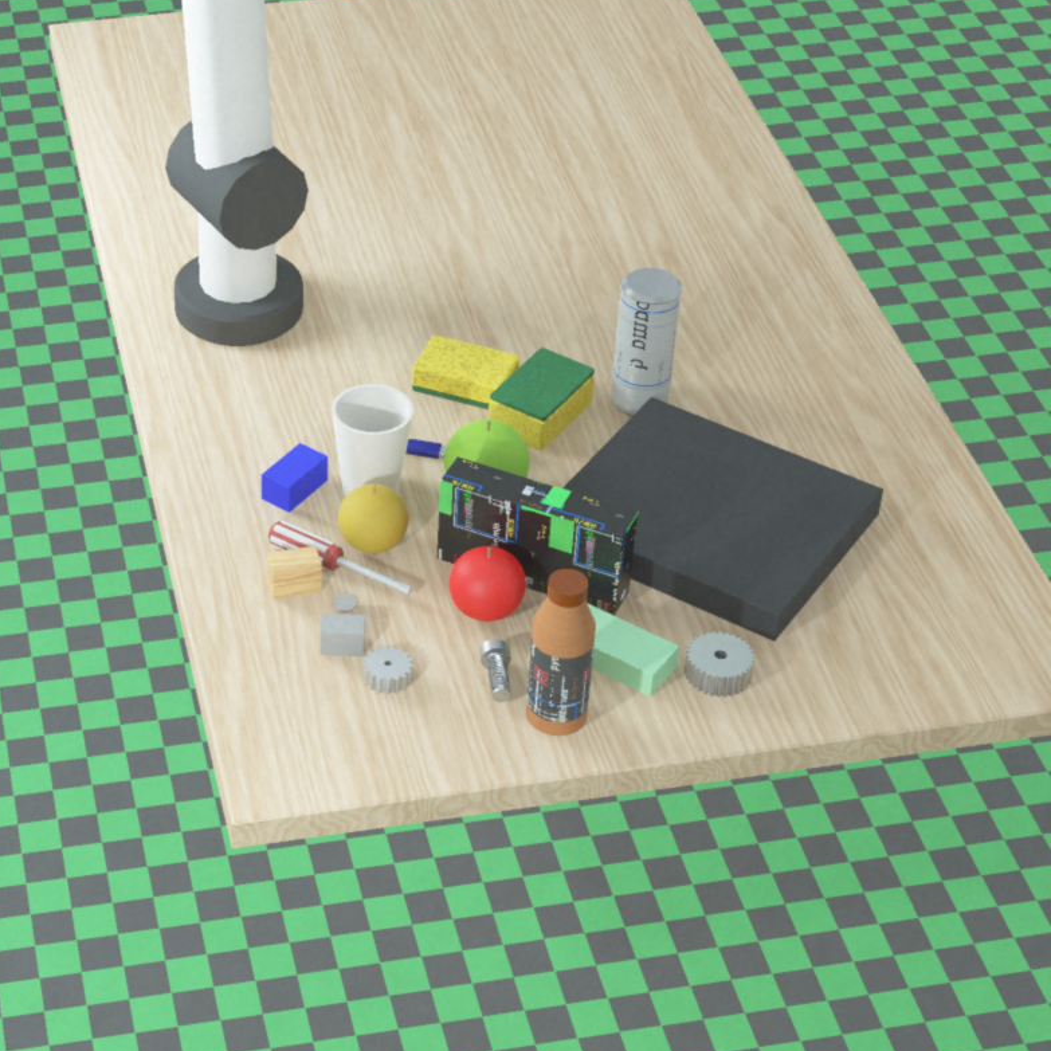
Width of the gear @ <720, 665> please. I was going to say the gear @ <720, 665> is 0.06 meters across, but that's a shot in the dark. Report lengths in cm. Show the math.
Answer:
Depth ≈ 205.5 cm
Opposite edges: (685, 665), (753, 665)
Size in pixels = 753 - 685 = 68 px
Focal length ≈ 2570 px
Real size = depth · size in pixels / focal length = 205.5 · 68 / 2570 = 5.4 cm
